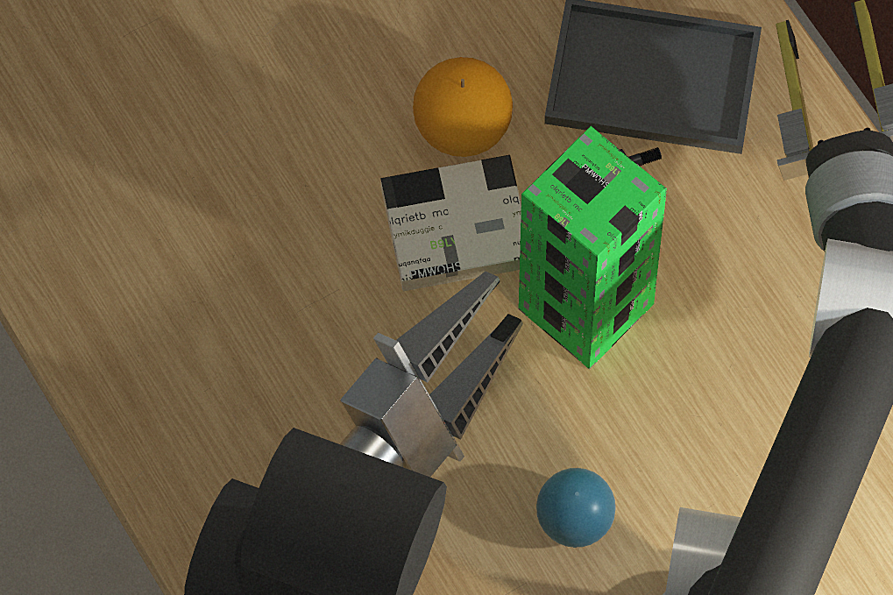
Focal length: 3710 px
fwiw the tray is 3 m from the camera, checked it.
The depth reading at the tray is 3 m.
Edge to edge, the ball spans 0.06 m.
